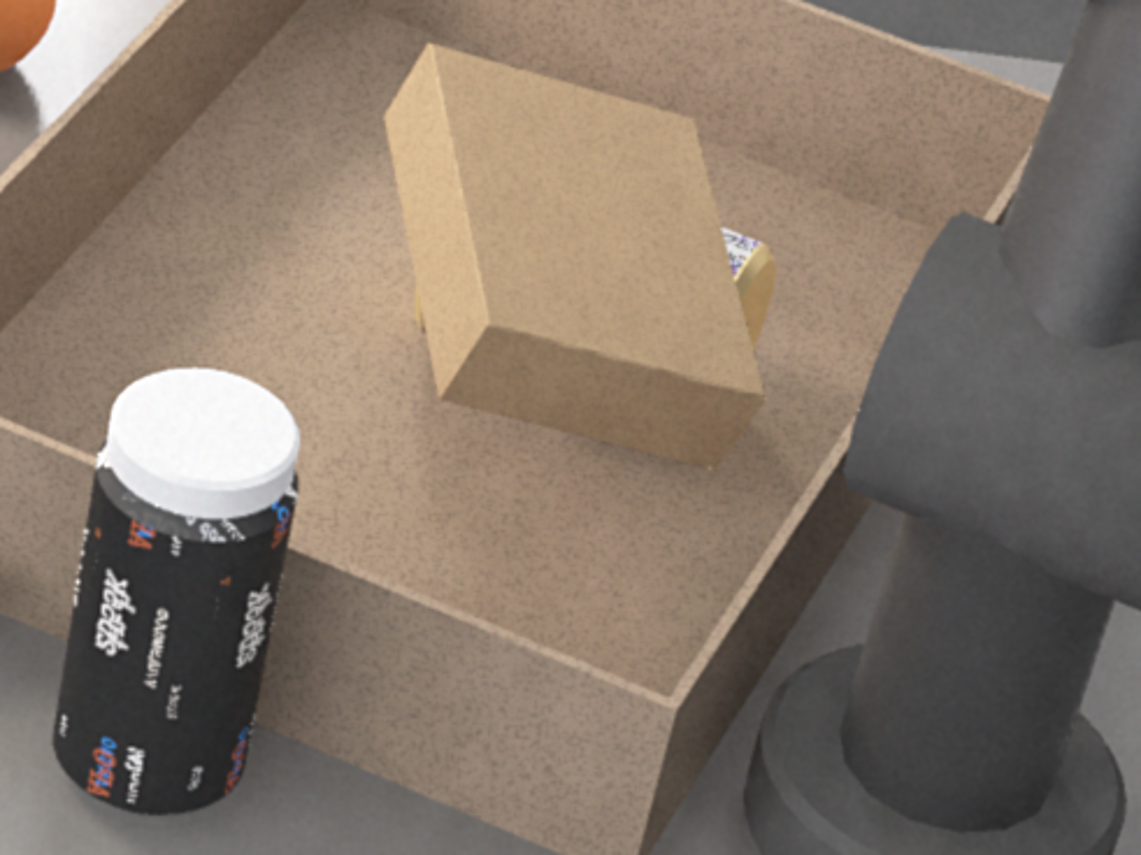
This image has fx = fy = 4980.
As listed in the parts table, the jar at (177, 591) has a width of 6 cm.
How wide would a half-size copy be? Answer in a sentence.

It works out to 3 cm.

